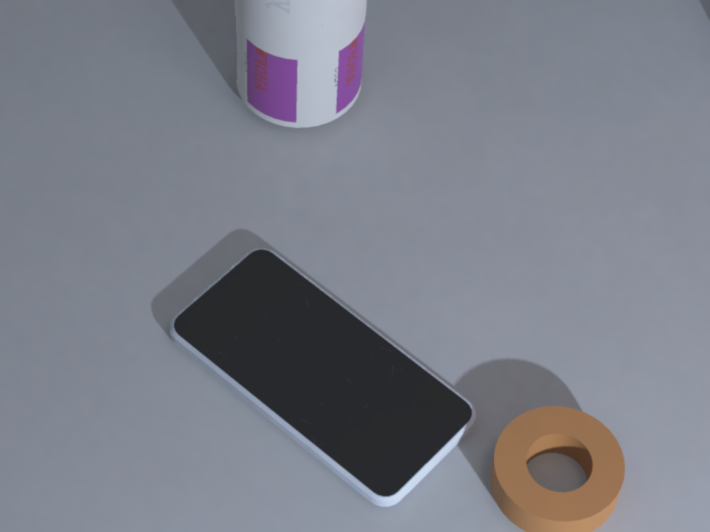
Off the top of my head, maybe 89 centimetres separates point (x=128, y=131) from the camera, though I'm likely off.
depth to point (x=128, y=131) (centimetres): 107
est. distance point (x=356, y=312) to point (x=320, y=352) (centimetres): 4
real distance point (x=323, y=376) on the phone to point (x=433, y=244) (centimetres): 10
